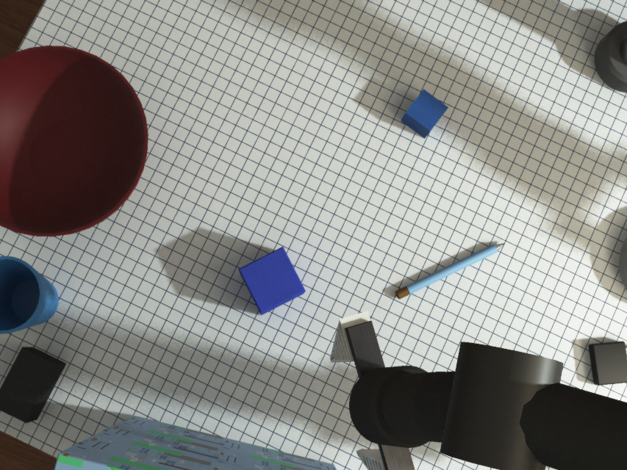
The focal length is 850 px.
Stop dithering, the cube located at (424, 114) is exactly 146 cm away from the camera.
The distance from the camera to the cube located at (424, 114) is 146 cm.
